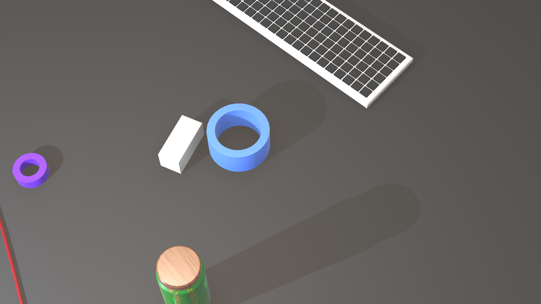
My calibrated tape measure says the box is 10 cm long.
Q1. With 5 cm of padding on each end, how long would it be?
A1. It works out to 20 cm.

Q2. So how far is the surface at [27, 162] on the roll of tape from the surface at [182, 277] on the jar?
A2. Straight line: 44.2 cm.

